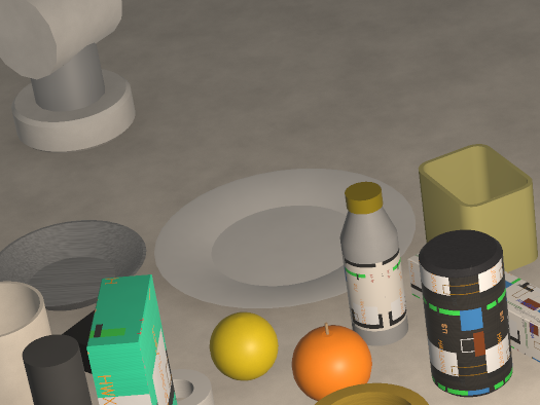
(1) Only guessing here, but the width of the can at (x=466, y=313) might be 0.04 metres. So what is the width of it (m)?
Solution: 0.07 metres.
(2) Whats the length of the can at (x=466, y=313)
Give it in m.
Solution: 0.13 metres.
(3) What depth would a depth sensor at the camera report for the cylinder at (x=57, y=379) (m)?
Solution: 1.75 metres.
